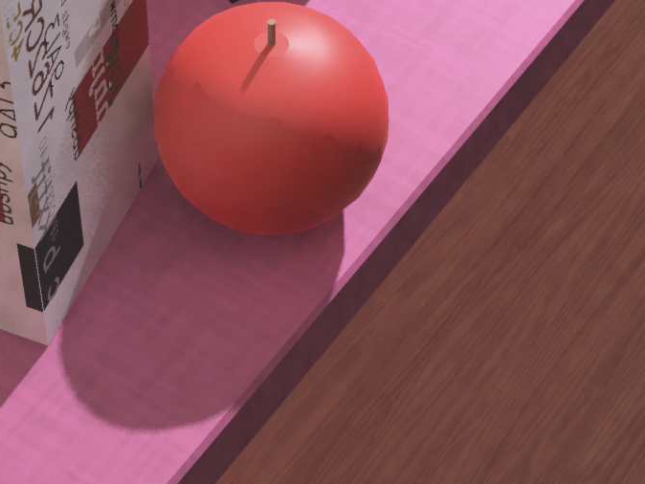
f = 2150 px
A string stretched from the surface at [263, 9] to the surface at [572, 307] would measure 1038mm.
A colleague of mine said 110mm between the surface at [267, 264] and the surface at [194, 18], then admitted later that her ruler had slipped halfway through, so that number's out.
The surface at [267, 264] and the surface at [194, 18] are 117mm apart.
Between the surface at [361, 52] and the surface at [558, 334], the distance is 1014mm.
